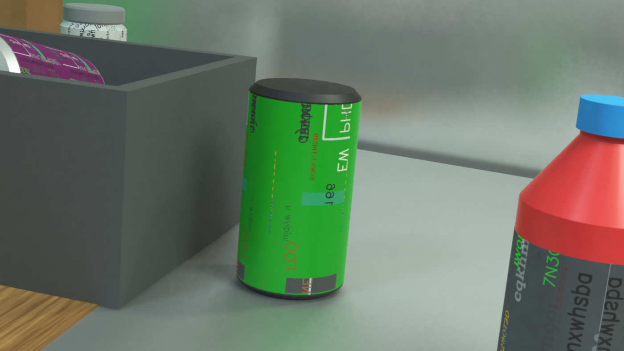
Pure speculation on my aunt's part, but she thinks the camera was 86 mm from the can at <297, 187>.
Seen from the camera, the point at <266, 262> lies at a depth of 549 mm.
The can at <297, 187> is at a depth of 535 mm.
